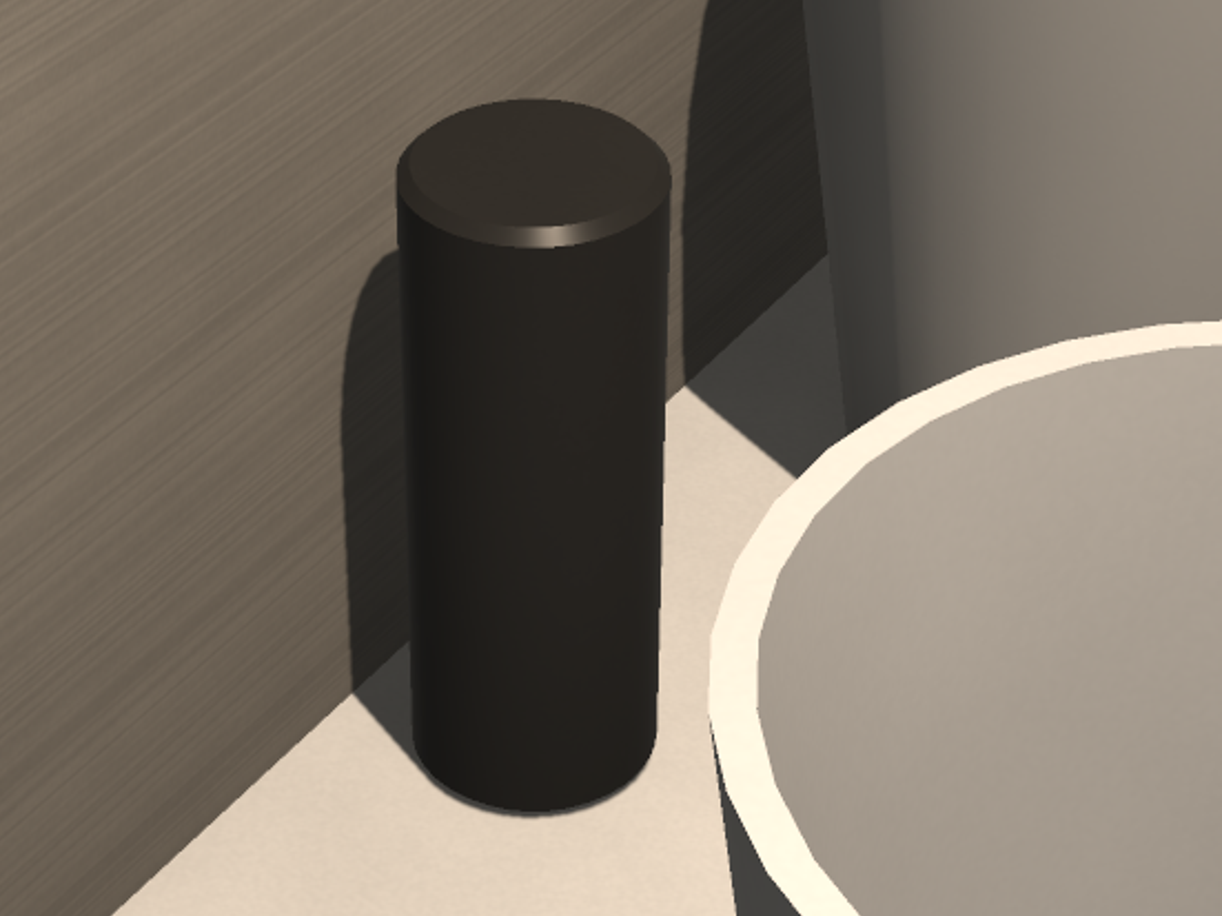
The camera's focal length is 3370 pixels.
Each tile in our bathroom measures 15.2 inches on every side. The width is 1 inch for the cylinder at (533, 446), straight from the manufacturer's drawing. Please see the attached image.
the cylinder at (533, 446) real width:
1 inch
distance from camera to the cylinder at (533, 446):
12.6 inches
